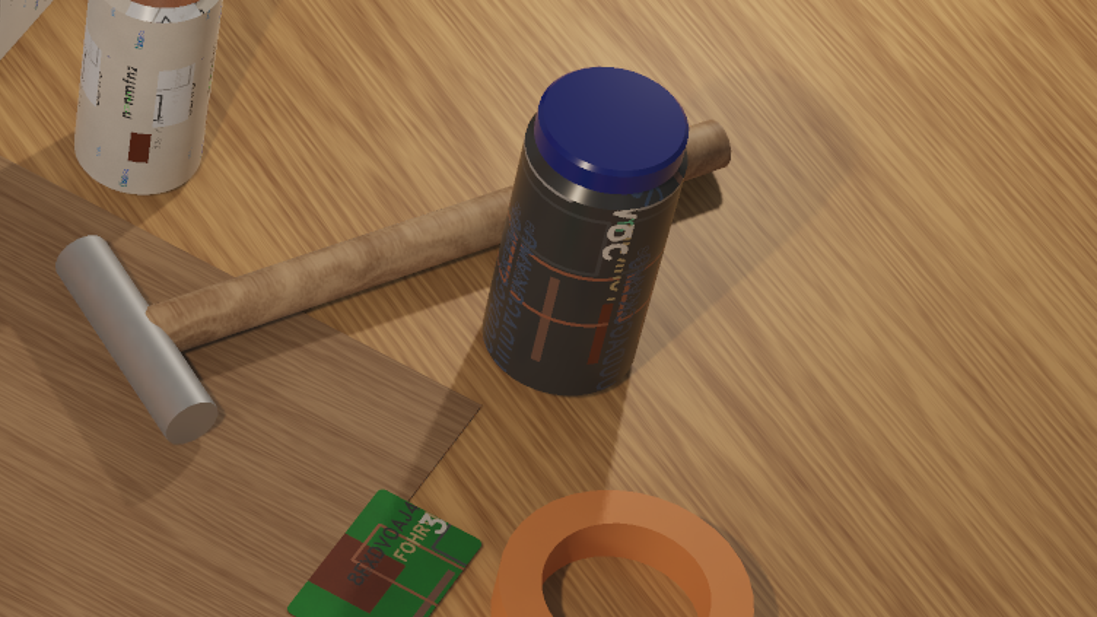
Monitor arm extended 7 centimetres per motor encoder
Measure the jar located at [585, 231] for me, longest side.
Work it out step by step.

Depth ≈ 177.7 cm
Endpoints: (540, 389), (628, 70)
Size in pixels = sqrt((628 - 540)^2 + (389 - 70)^2) = 331 px
Focal length ≈ 3930 px
Real size = depth * size in pixels / focal length = 177.7 * 331 / 3930 = 15.0 cm
